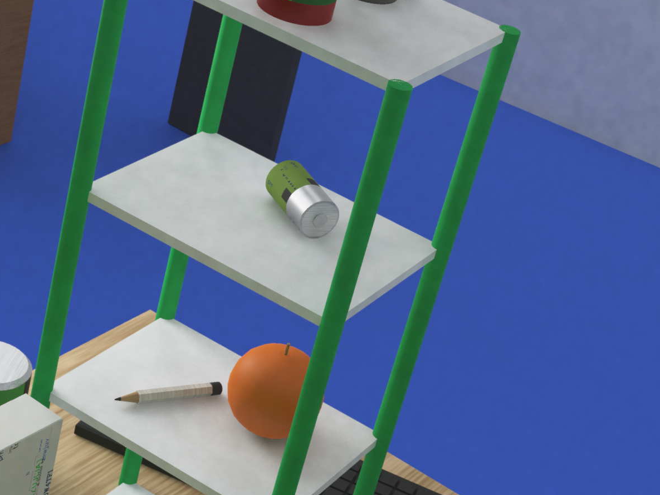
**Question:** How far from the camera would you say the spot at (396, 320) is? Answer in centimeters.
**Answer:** 342.4

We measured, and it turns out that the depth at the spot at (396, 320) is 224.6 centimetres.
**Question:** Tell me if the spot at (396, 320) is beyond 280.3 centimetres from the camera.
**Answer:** No.

